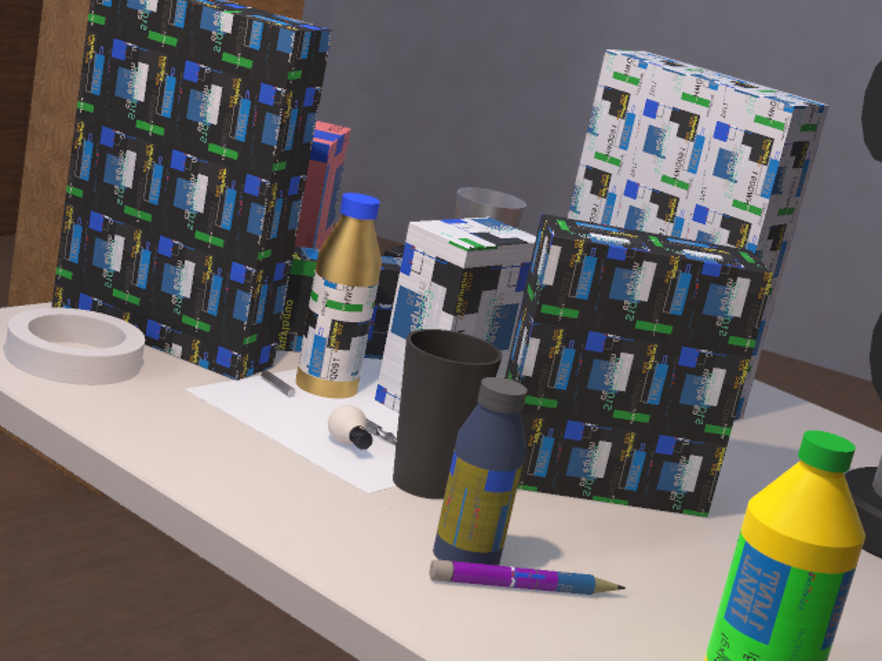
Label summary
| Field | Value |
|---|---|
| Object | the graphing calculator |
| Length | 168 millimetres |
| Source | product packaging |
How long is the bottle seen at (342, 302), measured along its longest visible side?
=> 167 millimetres.
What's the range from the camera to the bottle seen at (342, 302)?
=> 1246 millimetres.
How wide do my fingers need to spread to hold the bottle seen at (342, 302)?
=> 51 millimetres.
